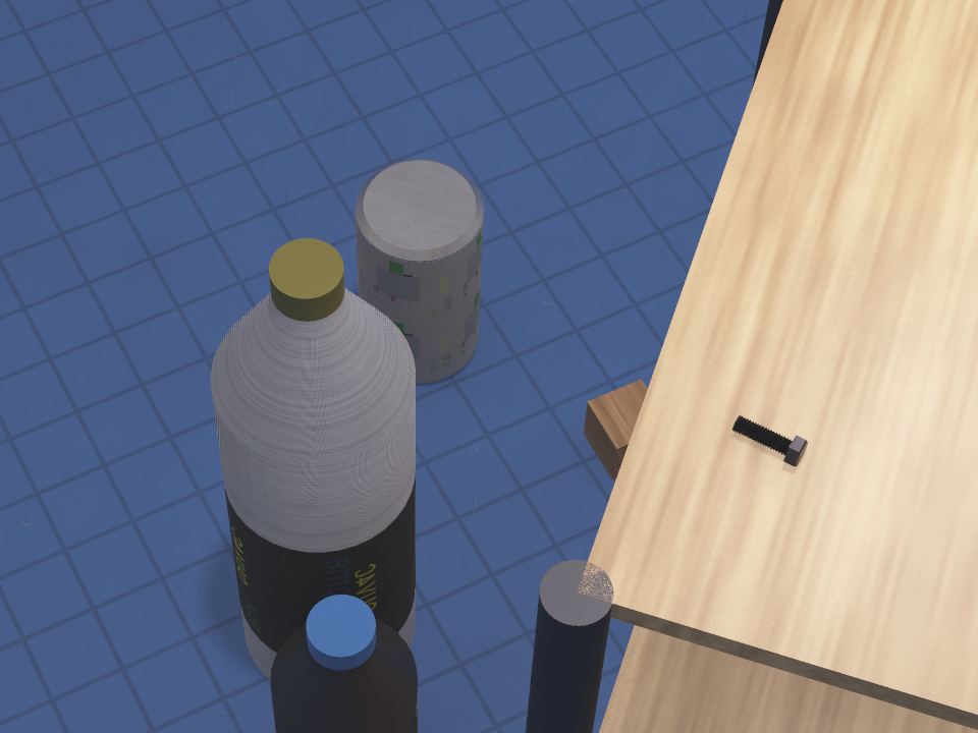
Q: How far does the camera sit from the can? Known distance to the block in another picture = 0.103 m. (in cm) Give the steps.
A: Real span ≈ 6.4 cm
Opposite edges: (358, 271), (480, 271)
Apparent span = 480 - 358 = 122 px
Focal length ≈ 2280 px
Depth = focal length × real span / apparent span = 2280 × 6.4 / 122 = 119.6 cm
